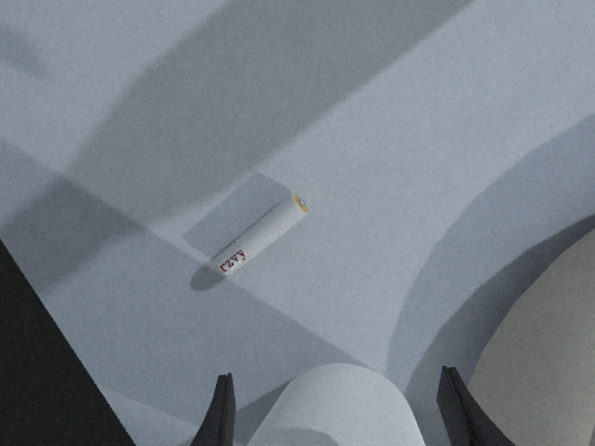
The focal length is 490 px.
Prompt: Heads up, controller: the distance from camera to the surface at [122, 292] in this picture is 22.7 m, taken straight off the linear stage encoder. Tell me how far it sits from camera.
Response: That 22.7 m doesn't fit this picture. I'd estimate 22.7 cm.

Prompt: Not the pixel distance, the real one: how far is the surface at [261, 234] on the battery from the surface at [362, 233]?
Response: 4.1 cm.

